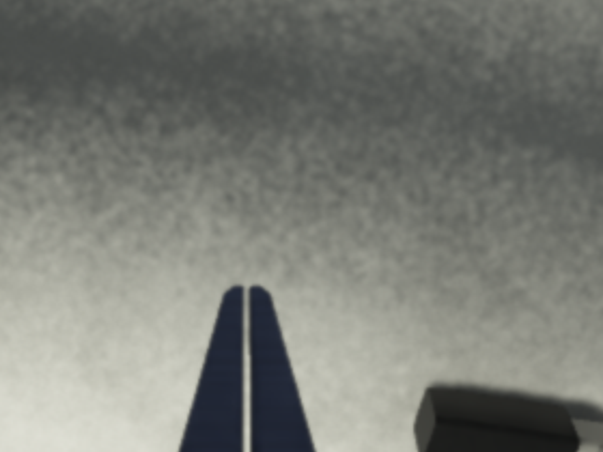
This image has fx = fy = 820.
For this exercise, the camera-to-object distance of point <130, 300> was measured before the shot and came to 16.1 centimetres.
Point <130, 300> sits 16.1 centimetres from the camera.
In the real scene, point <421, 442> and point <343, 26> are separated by 8.6 centimetres, point to point.
